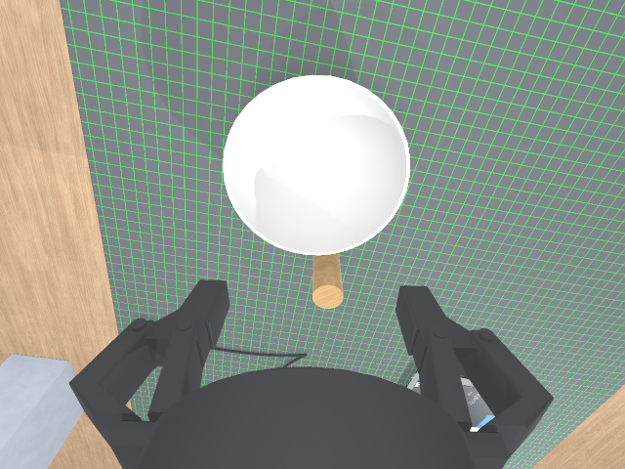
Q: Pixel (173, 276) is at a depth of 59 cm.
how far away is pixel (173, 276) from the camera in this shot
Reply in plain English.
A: Depth: 59 cm.
